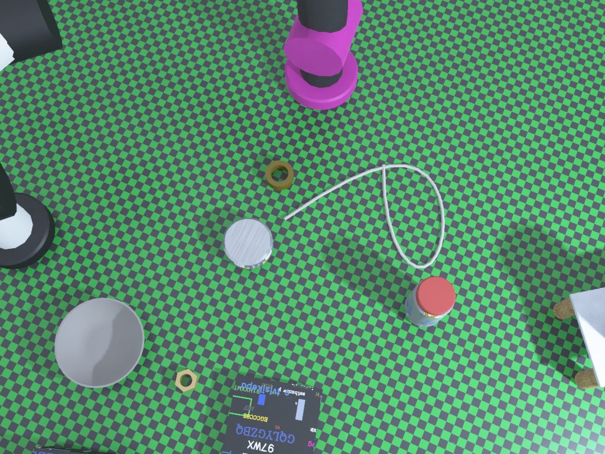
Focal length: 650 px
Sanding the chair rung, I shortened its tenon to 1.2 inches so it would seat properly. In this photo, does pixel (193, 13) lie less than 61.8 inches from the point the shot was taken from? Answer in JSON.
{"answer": true}
